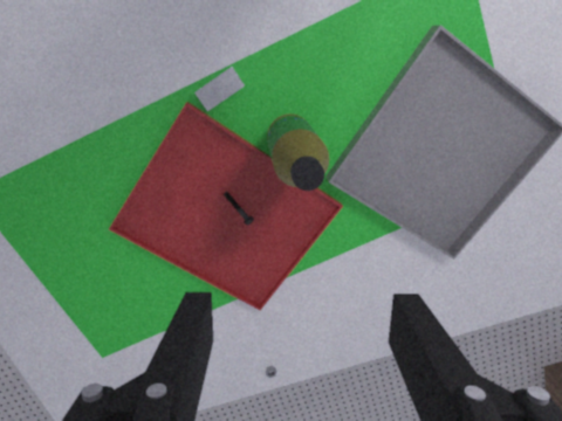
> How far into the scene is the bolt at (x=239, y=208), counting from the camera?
555 millimetres
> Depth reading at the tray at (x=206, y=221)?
568 millimetres
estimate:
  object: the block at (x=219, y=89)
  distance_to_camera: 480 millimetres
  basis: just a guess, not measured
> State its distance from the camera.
492 millimetres
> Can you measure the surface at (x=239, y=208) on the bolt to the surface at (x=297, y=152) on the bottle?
177 millimetres
